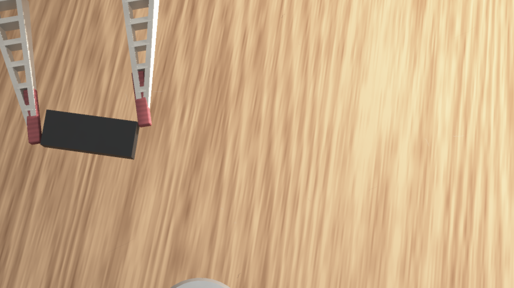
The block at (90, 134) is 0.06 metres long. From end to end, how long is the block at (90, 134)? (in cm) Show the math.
Actual span ≈ 6.0 cm (given)
Answer: 6.0 cm
